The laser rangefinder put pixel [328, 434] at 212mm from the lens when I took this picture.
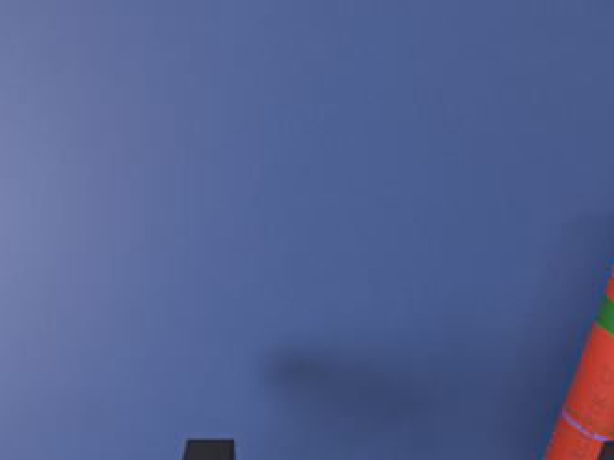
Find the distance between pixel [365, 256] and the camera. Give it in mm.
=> Pixel [365, 256] sits 198mm from the camera.
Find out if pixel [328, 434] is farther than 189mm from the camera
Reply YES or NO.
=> YES.
